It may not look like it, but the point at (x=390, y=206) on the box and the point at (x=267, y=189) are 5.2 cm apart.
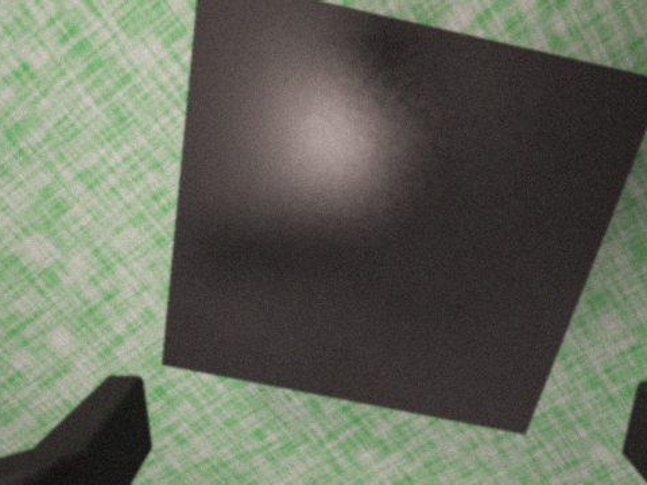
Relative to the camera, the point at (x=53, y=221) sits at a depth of 25.8 cm.
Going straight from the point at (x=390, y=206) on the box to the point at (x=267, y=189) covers 5.2 cm.
